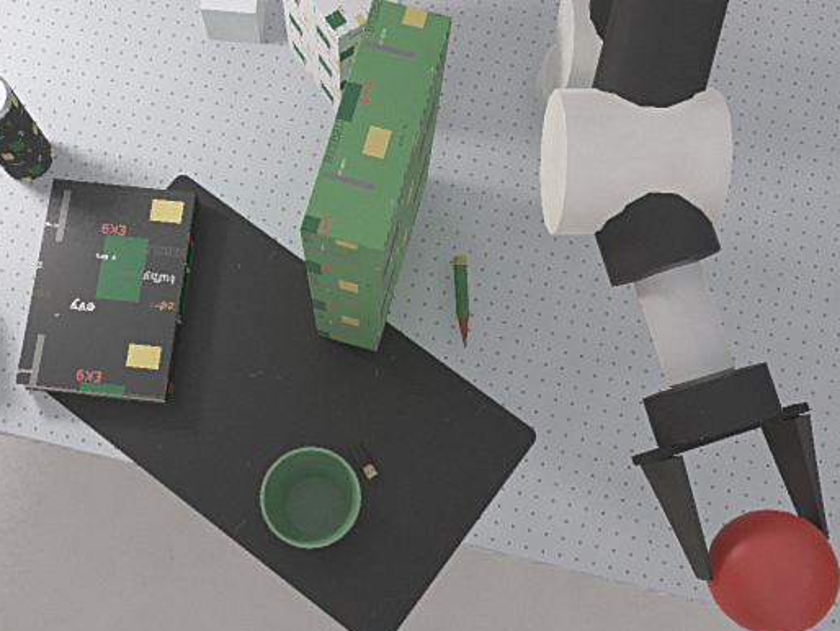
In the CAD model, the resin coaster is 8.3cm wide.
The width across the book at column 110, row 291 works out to 14.8cm.
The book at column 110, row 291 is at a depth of 97.8cm.
